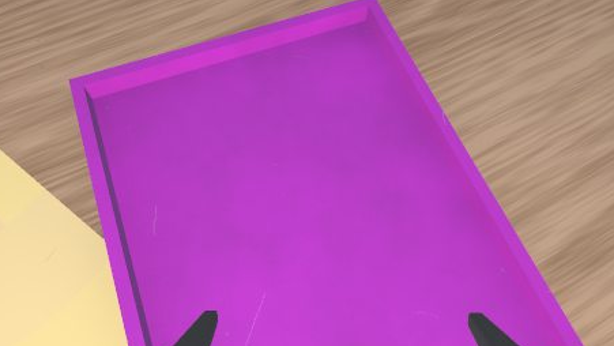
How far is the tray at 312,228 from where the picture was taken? 0.225 meters
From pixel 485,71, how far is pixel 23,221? 0.252 meters
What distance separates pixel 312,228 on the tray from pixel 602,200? 0.147 meters
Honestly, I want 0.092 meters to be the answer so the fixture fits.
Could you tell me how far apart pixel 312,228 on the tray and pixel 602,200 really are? 0.147 meters
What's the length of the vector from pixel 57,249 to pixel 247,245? 0.086 meters
